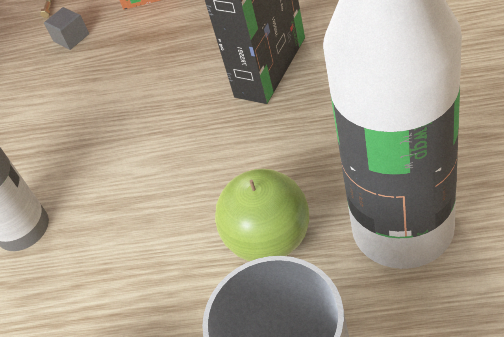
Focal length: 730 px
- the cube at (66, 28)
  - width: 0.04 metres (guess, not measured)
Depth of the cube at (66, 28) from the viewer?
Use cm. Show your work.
Physical span: about 4.1 cm
Edge pixels: (52, 39), (81, 16)
Span in the image = sqrt((81 - 52)^2 + (39 - 16)^2) = 37 px
Distance = focal length * physical span / span in the image = 730 * 4.1 / 37 = 80.9 cm
